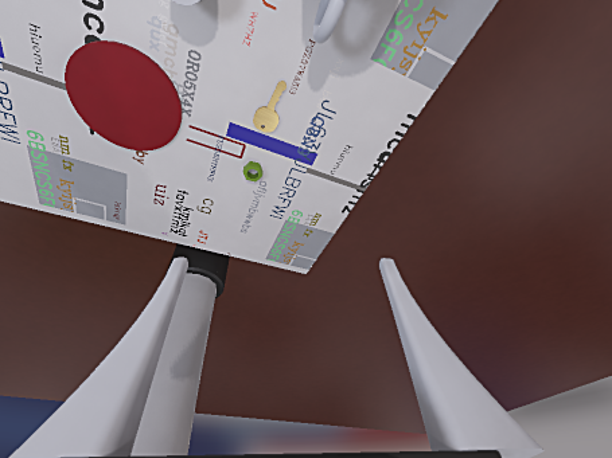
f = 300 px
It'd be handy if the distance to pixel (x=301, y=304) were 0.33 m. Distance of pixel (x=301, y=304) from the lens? Depth: 2.125 m.
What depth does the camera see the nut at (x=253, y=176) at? Roughly 0.335 m from the viewpoint.
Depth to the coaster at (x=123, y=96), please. 0.268 m.
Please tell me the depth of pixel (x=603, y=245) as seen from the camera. Its depth is about 1.816 m.
